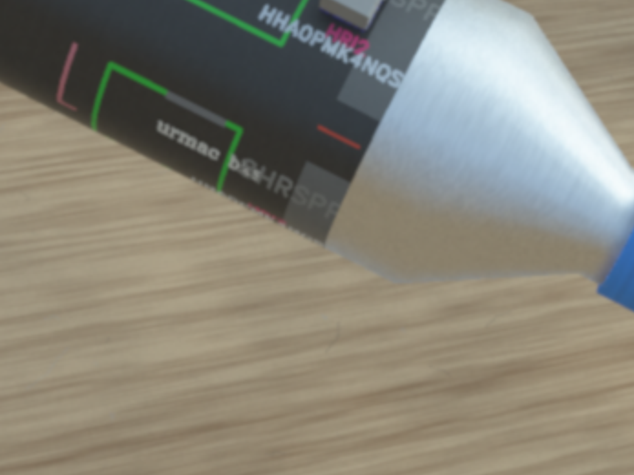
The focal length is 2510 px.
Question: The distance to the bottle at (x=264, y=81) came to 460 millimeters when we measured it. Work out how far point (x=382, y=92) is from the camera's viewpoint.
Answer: 458 millimeters.

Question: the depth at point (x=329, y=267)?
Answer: 632 millimeters.

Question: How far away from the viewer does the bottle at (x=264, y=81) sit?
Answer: 460 millimeters.

